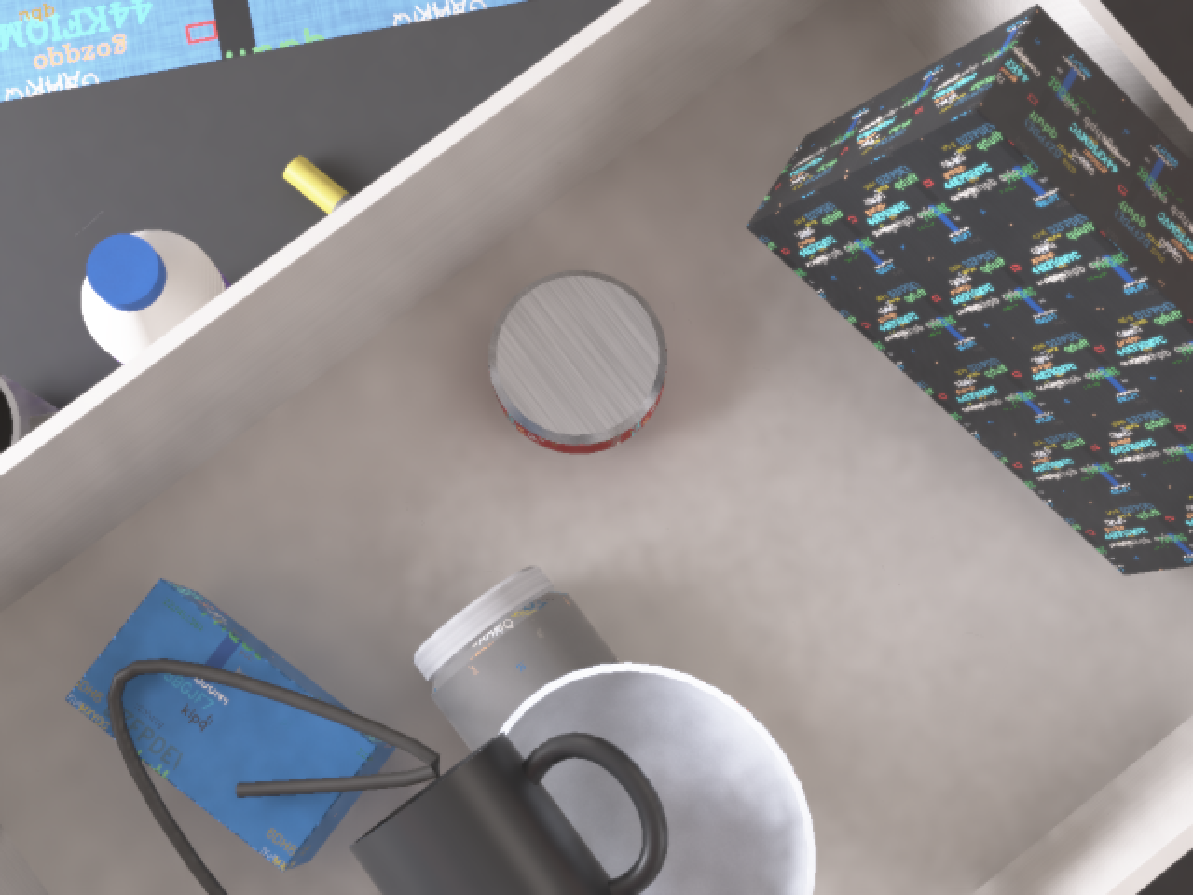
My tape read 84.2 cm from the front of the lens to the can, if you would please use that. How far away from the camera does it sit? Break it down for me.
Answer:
Depth ≈ 84.2 cm (as stated)
So the depth is 84.2 cm.
